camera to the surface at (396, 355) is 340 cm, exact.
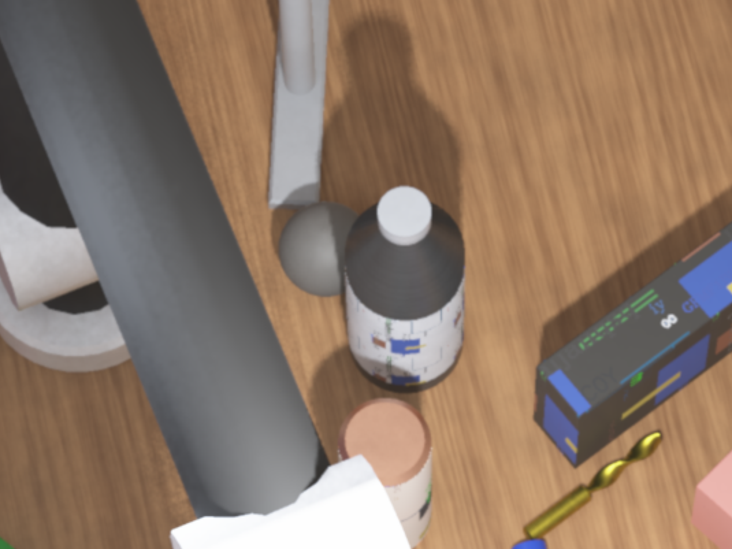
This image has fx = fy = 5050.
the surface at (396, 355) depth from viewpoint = 340 cm
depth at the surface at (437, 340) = 339 cm
